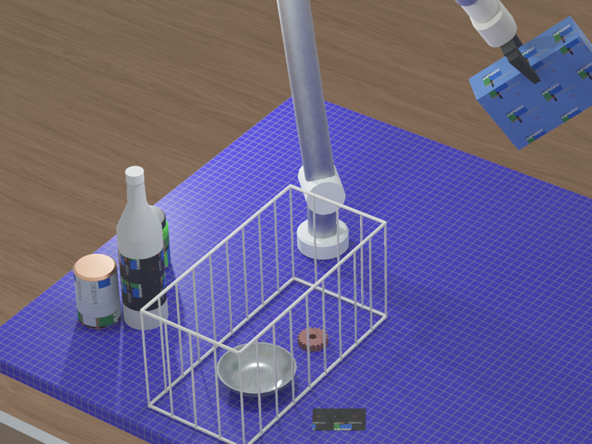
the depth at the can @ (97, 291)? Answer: The can @ (97, 291) sits about 4.12 m away.
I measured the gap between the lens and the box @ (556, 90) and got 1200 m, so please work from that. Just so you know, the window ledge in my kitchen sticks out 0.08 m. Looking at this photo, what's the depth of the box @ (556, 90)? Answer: It looks closer to 4.22 m, so I'd double-check that 1200 m.
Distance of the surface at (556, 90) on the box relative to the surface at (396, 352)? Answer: It's about 0.54 m.
